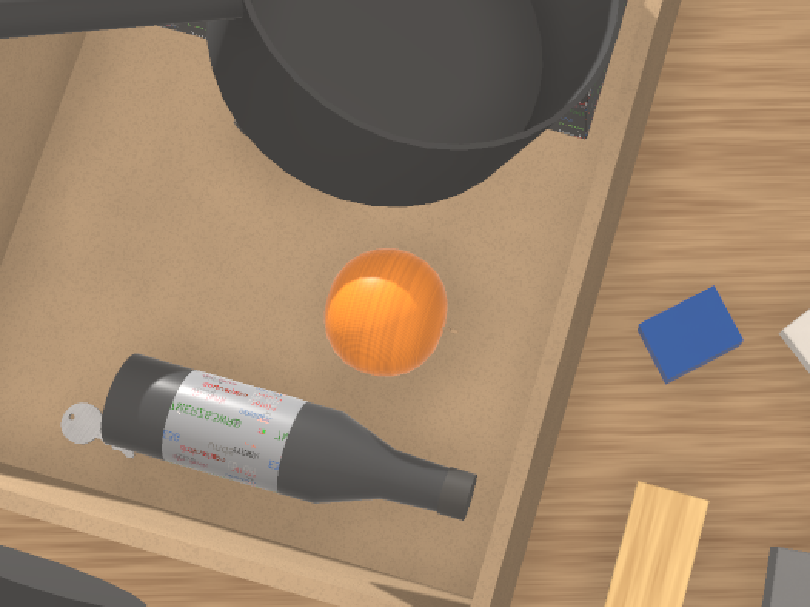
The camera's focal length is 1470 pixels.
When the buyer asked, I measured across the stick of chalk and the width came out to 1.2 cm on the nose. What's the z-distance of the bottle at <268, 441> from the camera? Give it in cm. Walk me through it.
Physical size ≈ 5.8 cm
Endpoints: (276, 492), (302, 401)
Size in the image = √((302 - 276)² + (492 - 401)²) = 95 px
Distance from the camera = focal length × physical size / size in the image = 1470 × 5.8 / 95 = 89.7 cm
